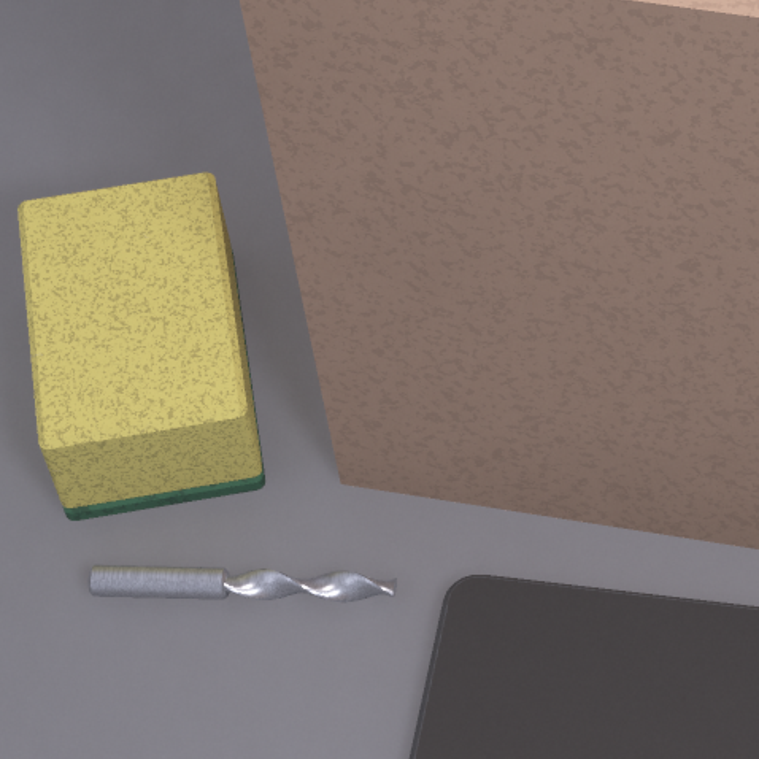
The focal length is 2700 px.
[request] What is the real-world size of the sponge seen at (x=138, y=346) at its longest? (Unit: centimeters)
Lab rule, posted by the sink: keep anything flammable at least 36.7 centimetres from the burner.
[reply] 9.5 centimetres
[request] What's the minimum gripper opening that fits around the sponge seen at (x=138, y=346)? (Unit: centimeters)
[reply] 5.9 centimetres
